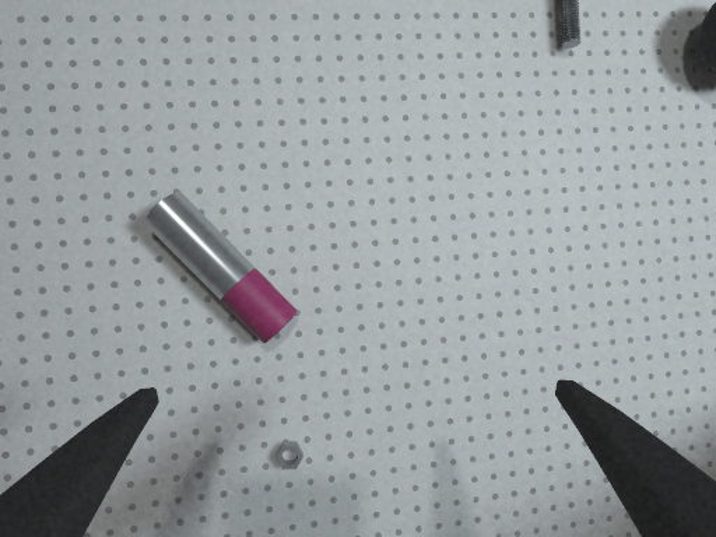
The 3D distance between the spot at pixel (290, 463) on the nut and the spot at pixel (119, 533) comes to 7.1 cm.
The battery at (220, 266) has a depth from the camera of 17.3 cm.
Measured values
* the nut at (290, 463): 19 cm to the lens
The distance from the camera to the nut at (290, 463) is 19 cm.
